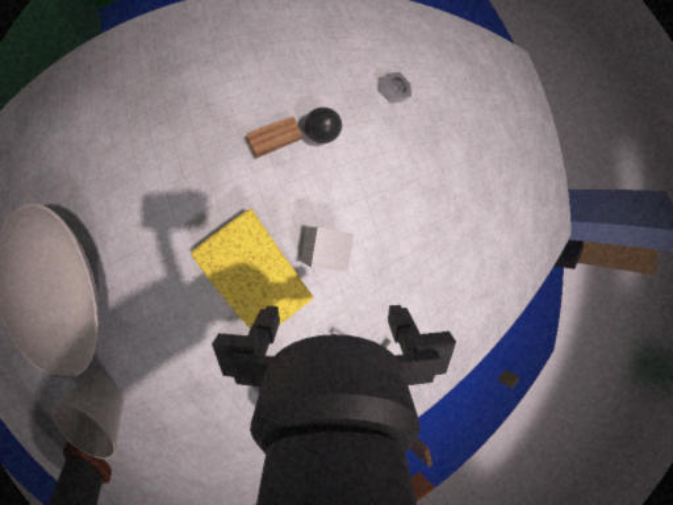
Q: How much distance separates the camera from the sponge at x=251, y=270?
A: 207mm
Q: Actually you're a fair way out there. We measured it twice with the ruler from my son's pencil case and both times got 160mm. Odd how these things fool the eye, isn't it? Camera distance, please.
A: 160mm
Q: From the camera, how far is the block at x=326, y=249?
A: 176mm
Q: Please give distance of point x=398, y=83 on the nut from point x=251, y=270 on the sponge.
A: 232mm
